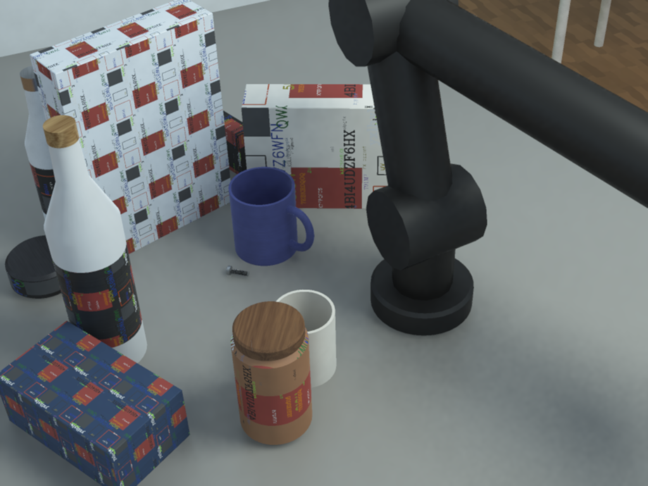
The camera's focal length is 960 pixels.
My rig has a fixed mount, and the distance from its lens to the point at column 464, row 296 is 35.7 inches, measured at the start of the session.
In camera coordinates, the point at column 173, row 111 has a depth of 37.6 inches.
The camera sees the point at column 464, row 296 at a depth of 35.7 inches.
